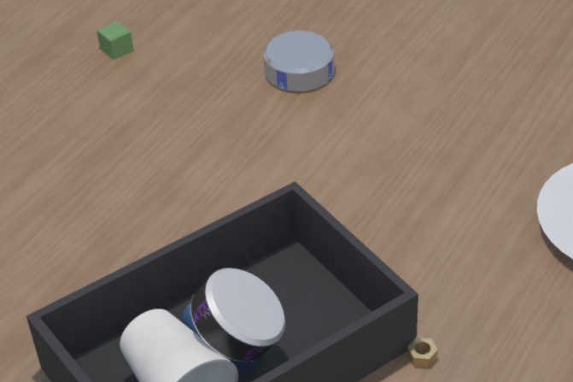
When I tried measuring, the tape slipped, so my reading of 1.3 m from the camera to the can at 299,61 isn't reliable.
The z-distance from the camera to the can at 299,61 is 1.5 m.
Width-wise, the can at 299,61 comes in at 0.08 m.
